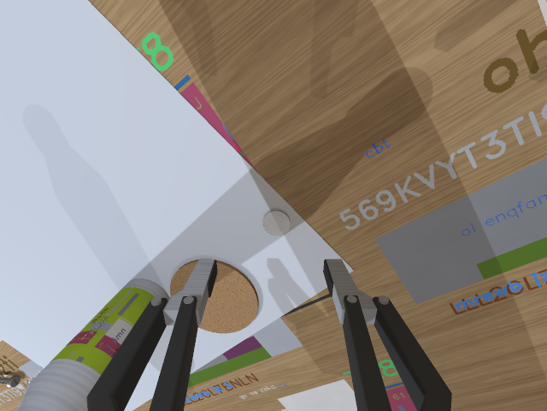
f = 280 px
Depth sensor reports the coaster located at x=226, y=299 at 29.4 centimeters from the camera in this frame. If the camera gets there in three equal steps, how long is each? 9.8 centimeters
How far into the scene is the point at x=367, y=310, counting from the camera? 12.8 centimeters
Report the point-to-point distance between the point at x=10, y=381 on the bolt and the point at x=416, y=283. 58.6 centimeters
